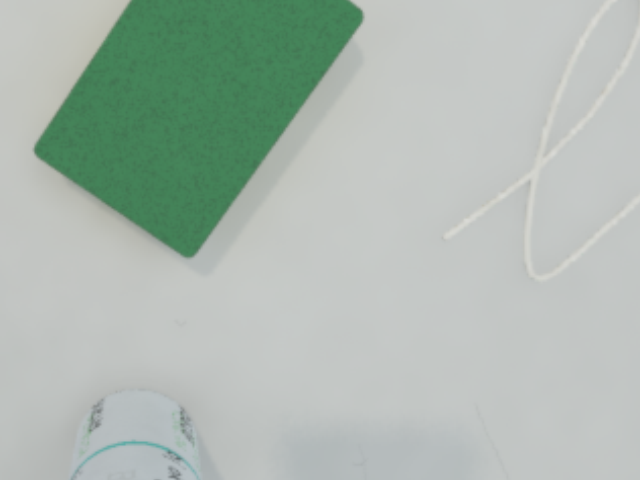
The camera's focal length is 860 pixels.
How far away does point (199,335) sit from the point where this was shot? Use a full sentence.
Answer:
In camera coordinates, point (199,335) has a depth of 369 millimetres.
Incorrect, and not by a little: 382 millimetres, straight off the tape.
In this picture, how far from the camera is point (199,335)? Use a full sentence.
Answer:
The distance between the lens and point (199,335) is 382 millimetres.
